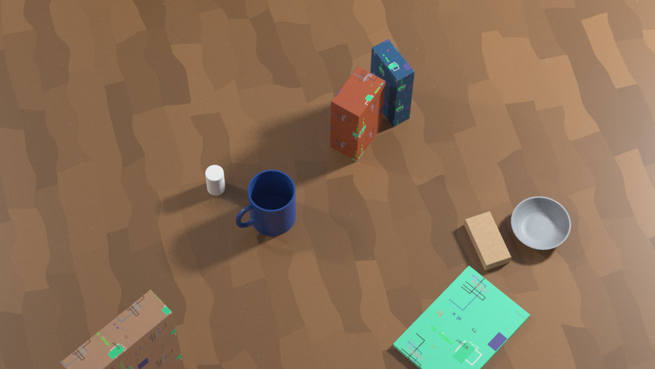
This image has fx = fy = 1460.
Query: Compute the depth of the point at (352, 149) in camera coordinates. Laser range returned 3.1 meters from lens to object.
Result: 3.1 meters
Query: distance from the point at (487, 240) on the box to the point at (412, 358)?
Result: approx. 0.3 meters
